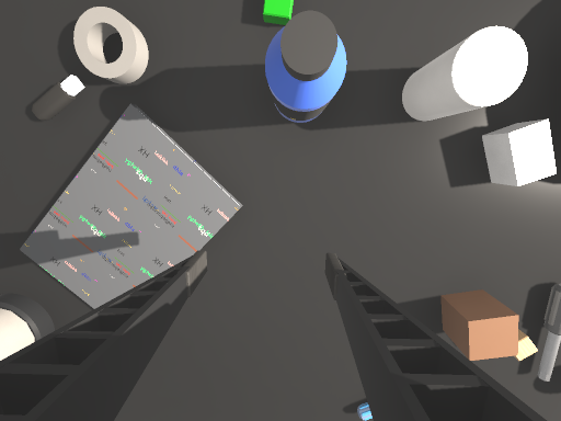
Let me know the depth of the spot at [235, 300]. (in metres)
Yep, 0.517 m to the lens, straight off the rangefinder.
0.517 m.
